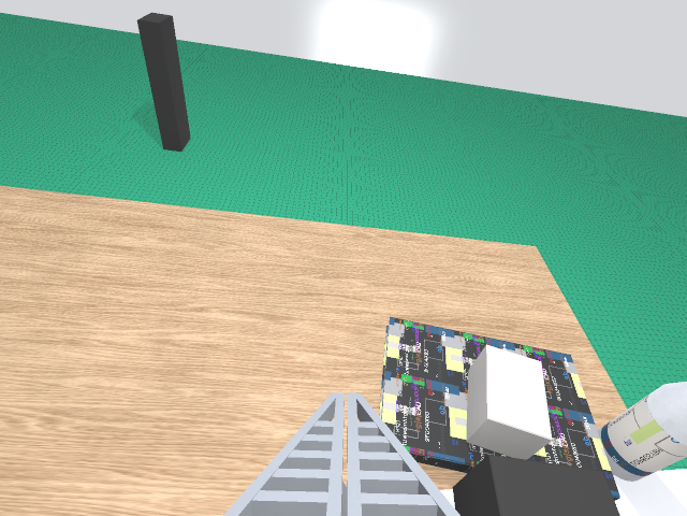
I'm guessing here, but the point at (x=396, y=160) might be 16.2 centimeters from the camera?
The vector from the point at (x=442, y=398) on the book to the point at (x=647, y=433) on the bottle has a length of 16.5 centimeters.
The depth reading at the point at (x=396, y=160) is 270.7 centimeters.
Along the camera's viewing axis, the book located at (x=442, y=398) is 36 centimeters out.
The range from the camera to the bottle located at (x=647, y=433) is 31 centimeters.
